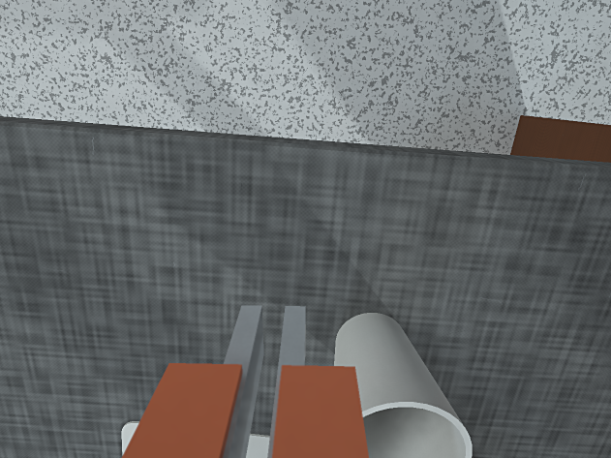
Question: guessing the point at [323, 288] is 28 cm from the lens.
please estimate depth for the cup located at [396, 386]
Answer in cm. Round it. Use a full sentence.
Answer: The distance between the lens and the cup located at [396, 386] is 18 cm.

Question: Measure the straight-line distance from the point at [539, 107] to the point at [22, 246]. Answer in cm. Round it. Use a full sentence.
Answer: The 3D distance between the point at [539, 107] and the point at [22, 246] comes to 122 cm.

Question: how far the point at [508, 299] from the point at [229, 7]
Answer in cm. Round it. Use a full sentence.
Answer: The segment joining the point at [508, 299] and the point at [229, 7] has a length of 101 cm.

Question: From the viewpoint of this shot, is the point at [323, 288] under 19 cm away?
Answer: nope

